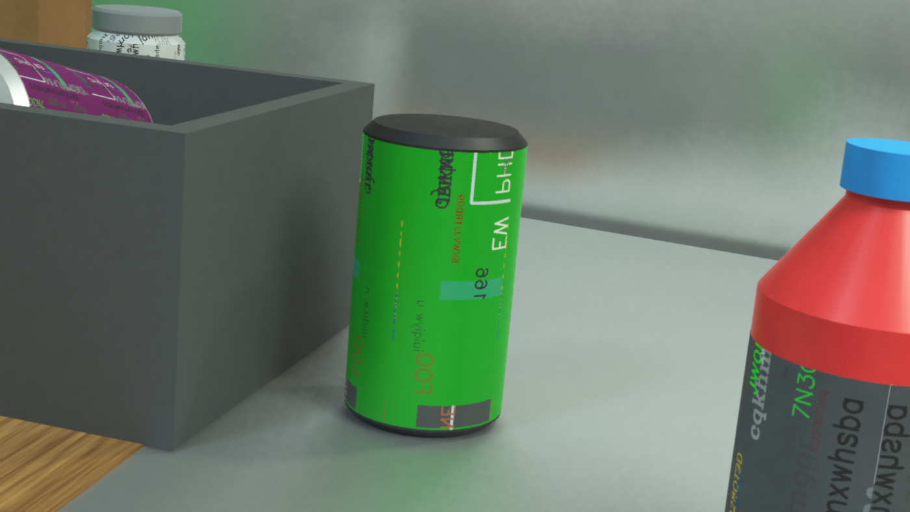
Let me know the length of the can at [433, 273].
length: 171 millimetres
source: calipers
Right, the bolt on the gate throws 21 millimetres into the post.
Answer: 171 millimetres
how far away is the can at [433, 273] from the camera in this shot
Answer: 700 millimetres
